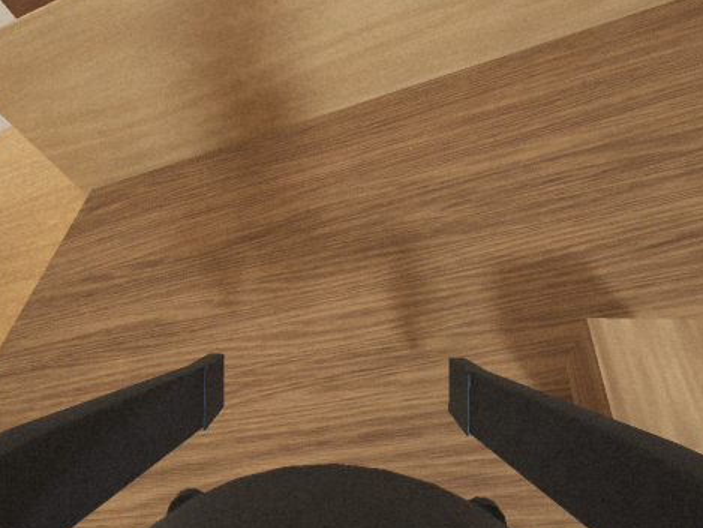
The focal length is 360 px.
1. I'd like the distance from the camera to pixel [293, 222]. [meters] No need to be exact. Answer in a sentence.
Its depth is about 0.3 meters.
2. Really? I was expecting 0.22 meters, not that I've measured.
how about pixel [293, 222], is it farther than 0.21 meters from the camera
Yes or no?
yes
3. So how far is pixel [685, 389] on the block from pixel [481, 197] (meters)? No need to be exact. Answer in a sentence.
I get 0.16 meters.
